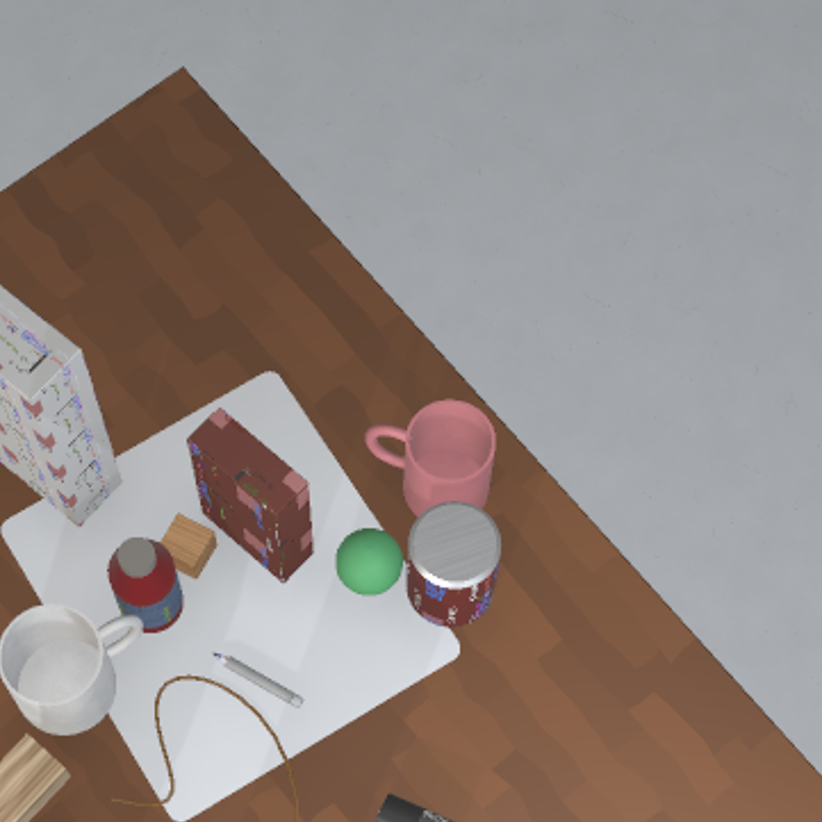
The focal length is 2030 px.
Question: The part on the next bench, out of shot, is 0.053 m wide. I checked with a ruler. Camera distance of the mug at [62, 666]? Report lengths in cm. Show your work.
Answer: Actual size ~ 10.2 cm
Endpoints: (1, 637), (115, 683)
Size in the image = sqrt((115 - 1)**2 + (683 - 637)**2) = 123 px
Depth = focal length * actual size / size in the image = 2030 * 10.2 / 123 = 168.3 cm
